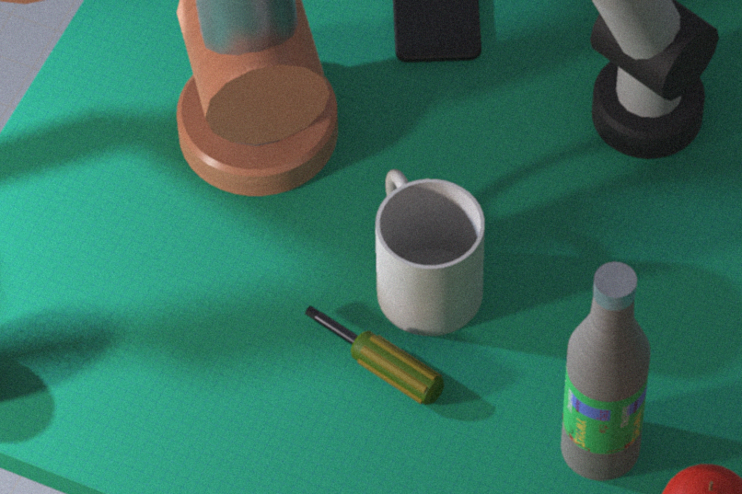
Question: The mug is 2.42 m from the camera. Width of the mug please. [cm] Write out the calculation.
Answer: Depth = 242.0 cm (given)
Endpoints: (376, 252), (482, 252)
Apparent size = 482 - 376 = 106 px
Focal length: about 3180 px
Real size = depth * apparent size / focal length = 242.0 * 106 / 3180 = 8.1 cm
